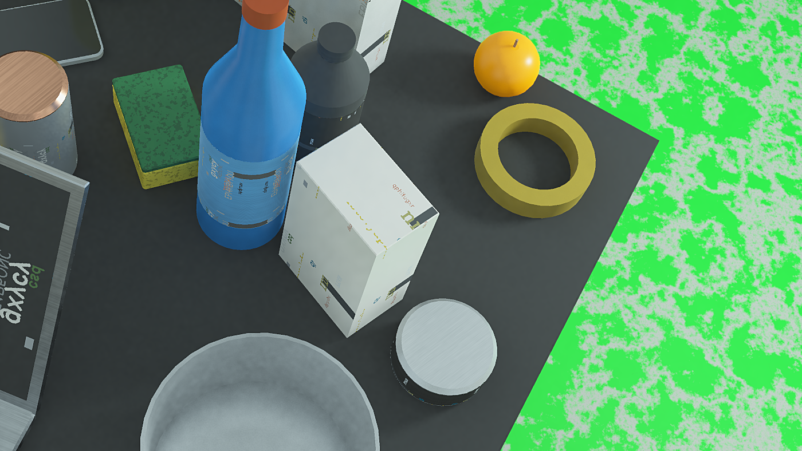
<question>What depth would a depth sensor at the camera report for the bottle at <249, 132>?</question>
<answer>approximately 857 mm</answer>
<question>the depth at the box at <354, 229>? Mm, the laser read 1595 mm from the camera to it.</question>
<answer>1595 mm</answer>
